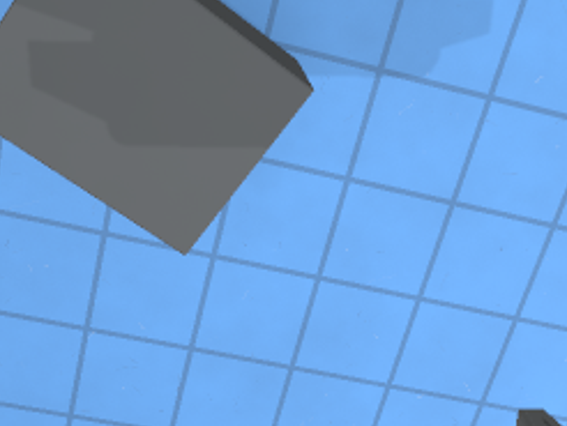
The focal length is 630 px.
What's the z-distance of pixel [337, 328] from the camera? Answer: 34.9 cm
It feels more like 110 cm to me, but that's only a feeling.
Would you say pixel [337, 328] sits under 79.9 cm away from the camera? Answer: Yes
